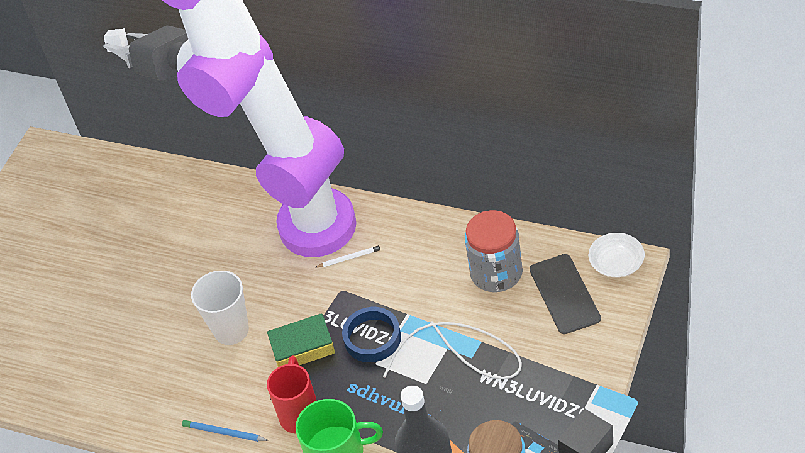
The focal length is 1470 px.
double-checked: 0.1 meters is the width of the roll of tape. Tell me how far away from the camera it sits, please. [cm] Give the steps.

Actual span = 10.0 cm (from the question)
Opposite edges: (344, 342), (399, 326)
Span in pixels = sqrt((399 - 344)^2 + (342 - 326)^2) = 57 px
Depth = focal length * actual span / span in pixels = 1470 * 10.0 / 57 = 257.9 cm
